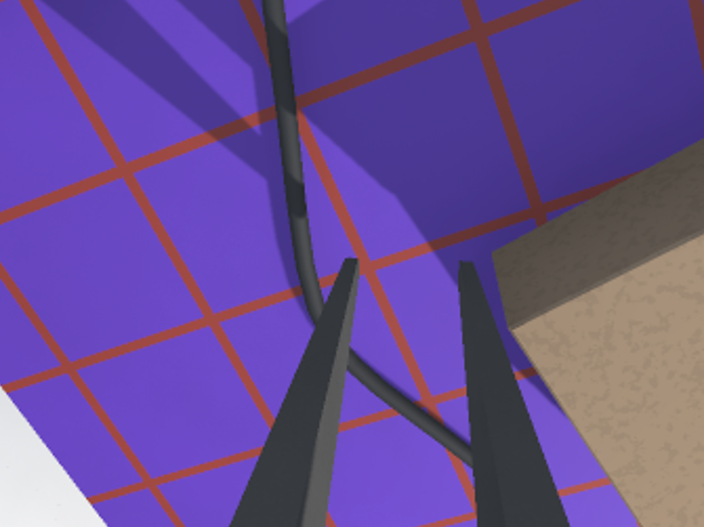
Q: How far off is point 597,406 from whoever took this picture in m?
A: 0.161
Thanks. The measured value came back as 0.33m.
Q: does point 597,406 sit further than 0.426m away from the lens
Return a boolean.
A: False
